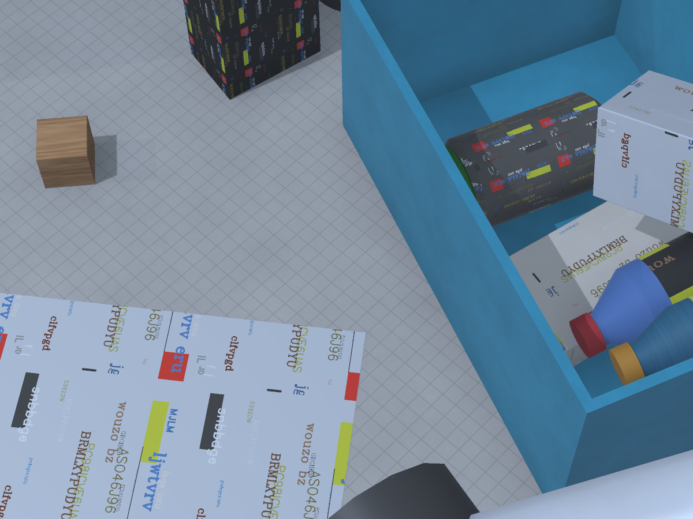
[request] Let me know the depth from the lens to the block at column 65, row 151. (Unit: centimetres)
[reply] 116.2
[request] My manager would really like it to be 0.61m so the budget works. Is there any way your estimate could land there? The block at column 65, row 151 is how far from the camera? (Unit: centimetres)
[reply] 116.2
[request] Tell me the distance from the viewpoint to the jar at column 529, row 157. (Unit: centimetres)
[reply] 111.2
